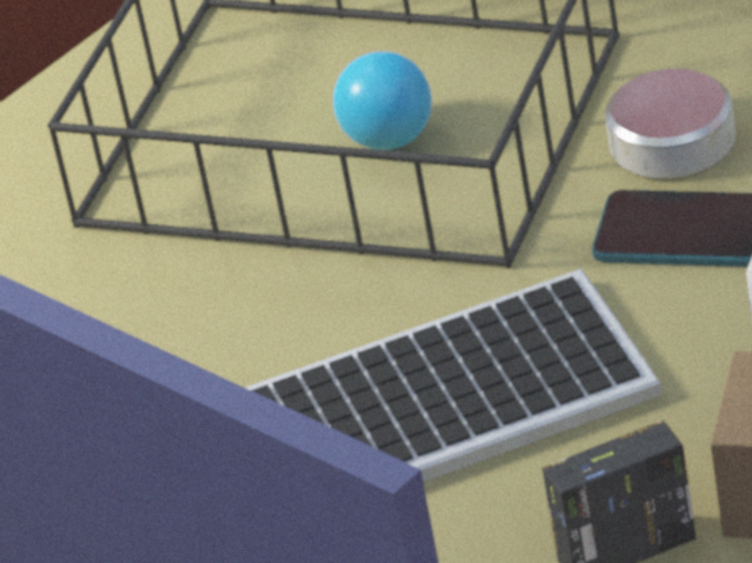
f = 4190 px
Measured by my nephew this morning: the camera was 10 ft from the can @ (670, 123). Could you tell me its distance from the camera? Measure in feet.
10 ft
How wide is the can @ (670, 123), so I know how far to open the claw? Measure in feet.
0.3 ft
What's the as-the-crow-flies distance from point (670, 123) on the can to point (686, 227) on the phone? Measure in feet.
0.3 ft
